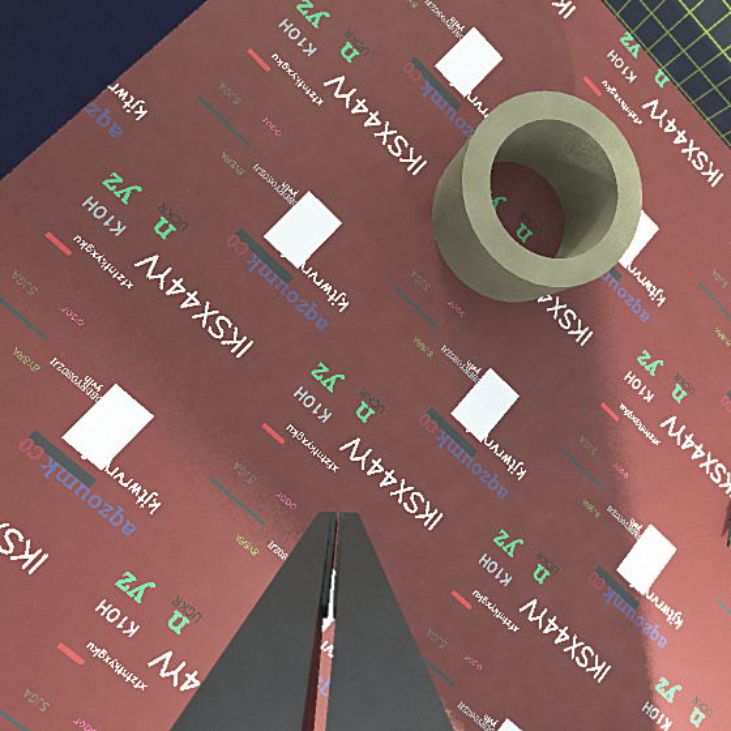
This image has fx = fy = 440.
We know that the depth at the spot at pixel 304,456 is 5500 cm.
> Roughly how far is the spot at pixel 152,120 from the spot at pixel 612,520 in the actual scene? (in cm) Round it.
37 cm
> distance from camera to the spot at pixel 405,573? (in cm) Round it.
27 cm
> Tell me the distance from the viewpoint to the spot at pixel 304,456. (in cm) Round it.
I think there's been a mix-up: it looks like 26 cm, not 5500 cm.
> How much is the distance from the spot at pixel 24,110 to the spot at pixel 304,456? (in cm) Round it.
63 cm
